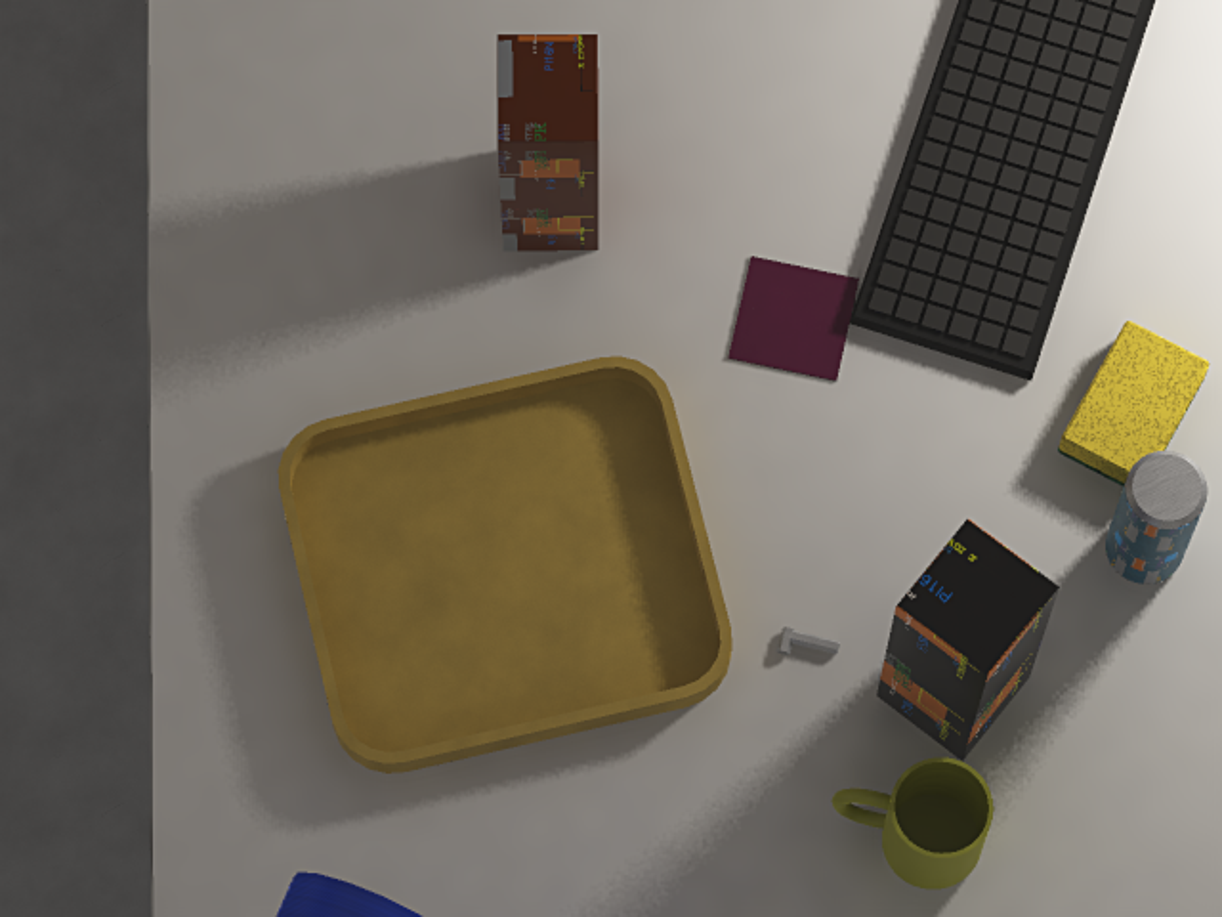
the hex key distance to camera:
310 cm
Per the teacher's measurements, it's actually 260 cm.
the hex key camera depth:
260 cm
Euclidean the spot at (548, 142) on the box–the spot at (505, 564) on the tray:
25 cm
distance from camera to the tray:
262 cm
